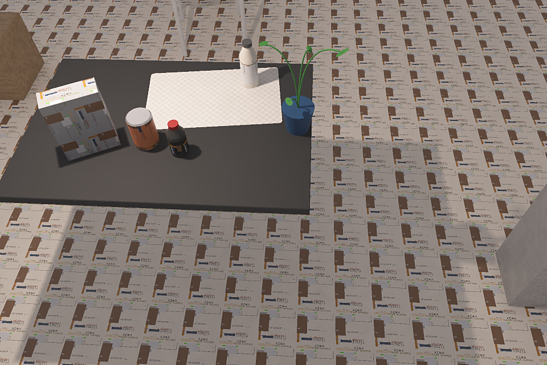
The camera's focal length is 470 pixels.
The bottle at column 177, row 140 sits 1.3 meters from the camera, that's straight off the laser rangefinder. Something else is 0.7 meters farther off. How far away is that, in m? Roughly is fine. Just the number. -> 2
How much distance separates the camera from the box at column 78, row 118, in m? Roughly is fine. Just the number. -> 1.3
